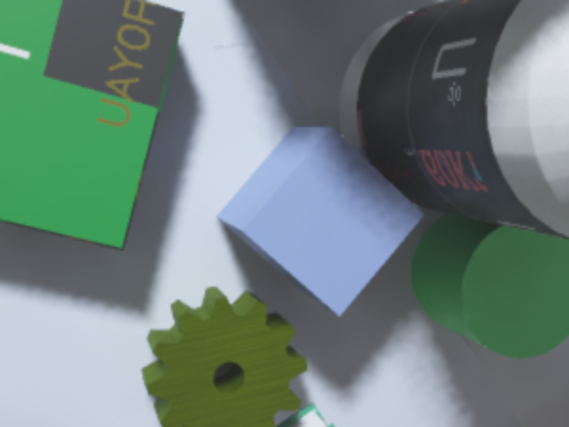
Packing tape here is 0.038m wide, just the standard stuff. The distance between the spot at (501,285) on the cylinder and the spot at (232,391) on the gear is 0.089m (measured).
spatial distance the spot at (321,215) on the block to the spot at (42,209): 0.078m
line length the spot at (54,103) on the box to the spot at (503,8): 0.119m
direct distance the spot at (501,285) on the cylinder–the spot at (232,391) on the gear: 0.089m
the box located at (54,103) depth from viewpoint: 0.22m
